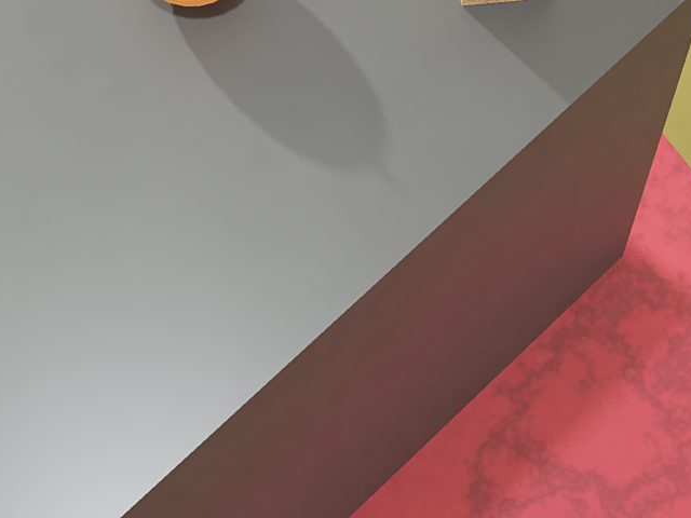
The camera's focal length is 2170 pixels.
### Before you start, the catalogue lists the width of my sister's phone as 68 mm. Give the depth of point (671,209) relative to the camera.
Maybe 1494 mm.

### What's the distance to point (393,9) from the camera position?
Depth: 1135 mm.

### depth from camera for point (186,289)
The depth is 1068 mm.

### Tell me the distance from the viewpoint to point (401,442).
Maybe 1364 mm.

